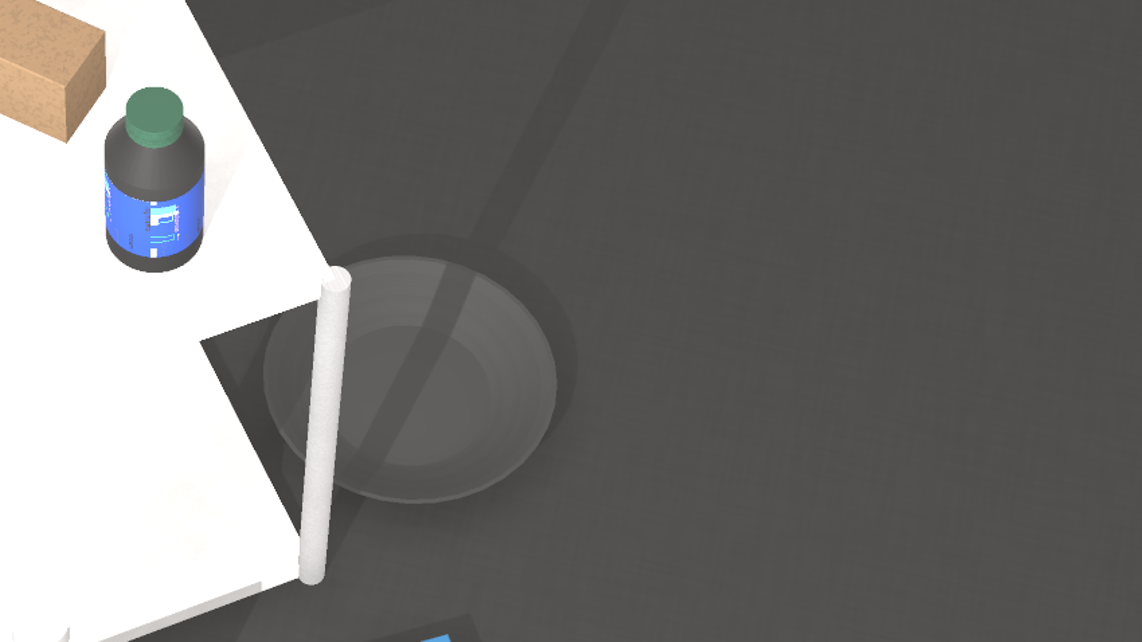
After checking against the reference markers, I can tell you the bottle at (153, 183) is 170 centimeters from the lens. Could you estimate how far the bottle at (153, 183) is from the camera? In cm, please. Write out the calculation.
Depth = 170.0 cm (given)
No estimate is needed, so the answer is 170.0 cm.
